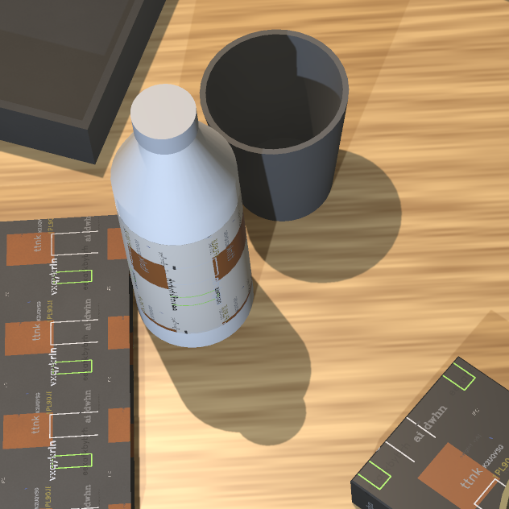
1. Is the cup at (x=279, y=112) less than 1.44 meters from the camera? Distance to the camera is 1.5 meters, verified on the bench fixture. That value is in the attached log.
no
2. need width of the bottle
0.07 meters
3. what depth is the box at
1.39 meters
